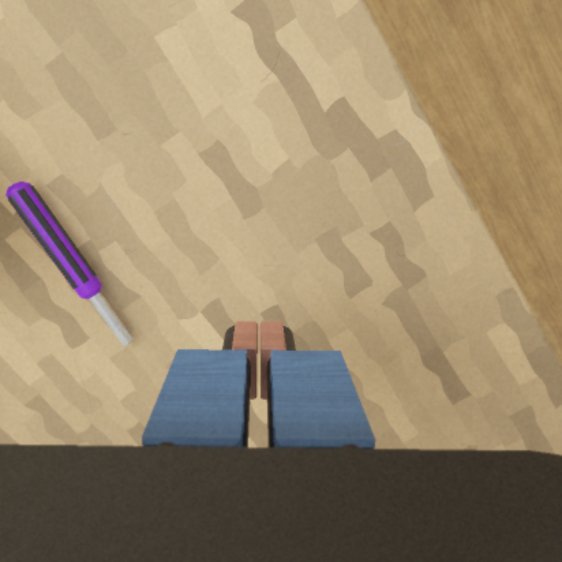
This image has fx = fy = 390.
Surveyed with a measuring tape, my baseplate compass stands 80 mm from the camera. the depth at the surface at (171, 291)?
254 mm

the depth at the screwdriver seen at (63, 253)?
227 mm

